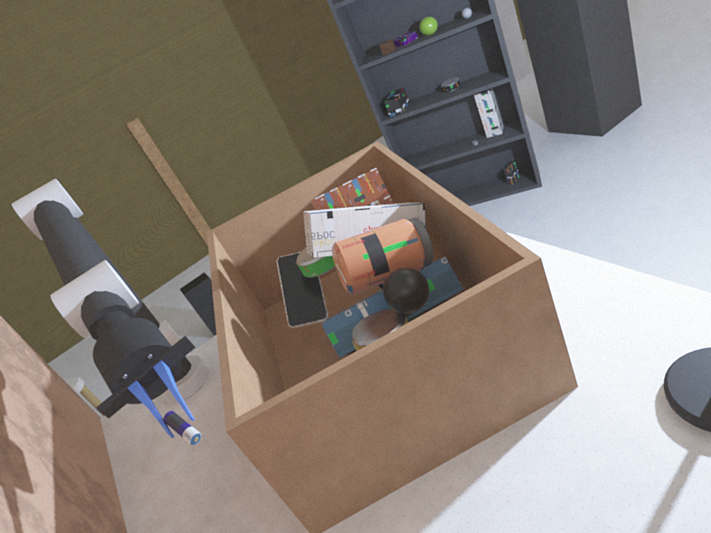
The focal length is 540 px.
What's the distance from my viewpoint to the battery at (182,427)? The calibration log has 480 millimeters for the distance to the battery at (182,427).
480 millimeters

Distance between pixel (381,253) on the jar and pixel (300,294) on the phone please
225 millimeters

